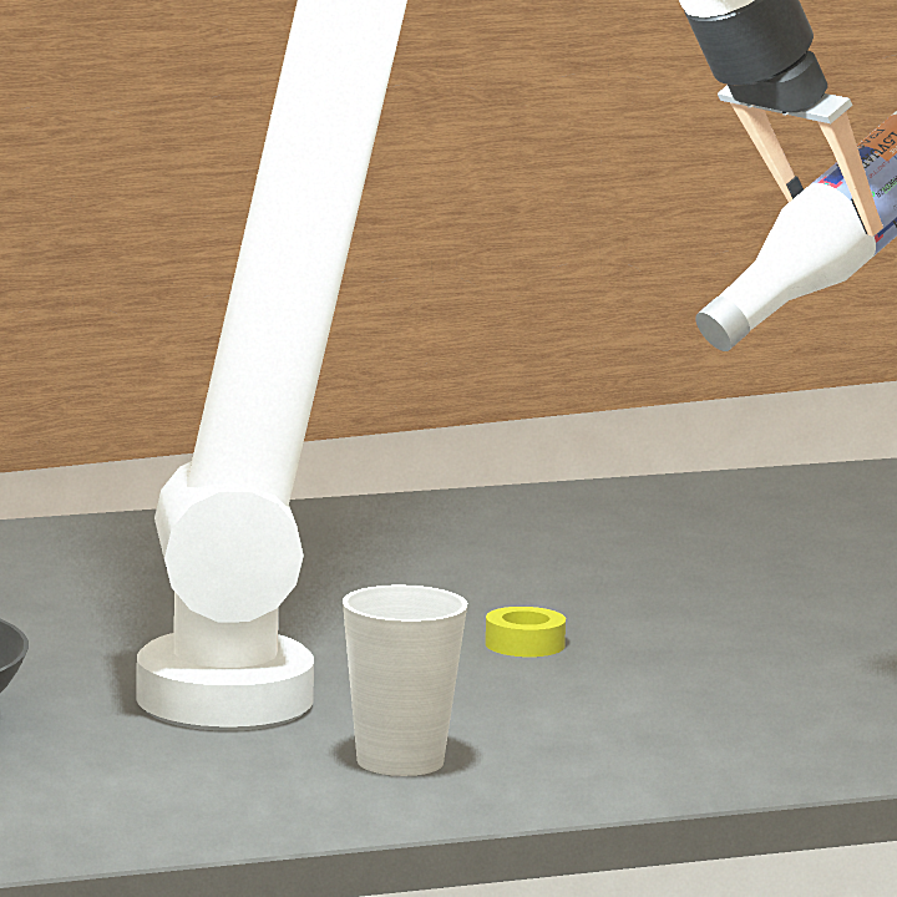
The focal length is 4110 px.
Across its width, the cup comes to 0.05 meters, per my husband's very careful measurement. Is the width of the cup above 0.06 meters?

No.

